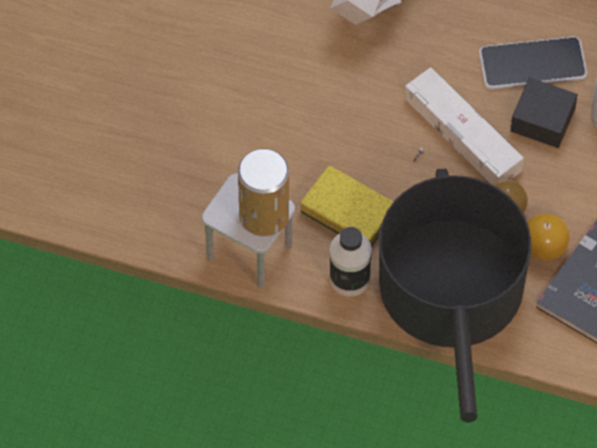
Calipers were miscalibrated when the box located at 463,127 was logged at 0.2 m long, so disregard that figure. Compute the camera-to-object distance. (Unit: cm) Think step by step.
Physical size ≈ 19.6 cm
Endpoints: (415, 79), (512, 177)
Size in pixels = √((512 − 415)² + (177 − 79)²) = 138 px
Focal length ≈ 3300 px
Depth = focal length × physical size ÷ size in pixels = 3300 × 19.6 ÷ 138 = 468.7 cm
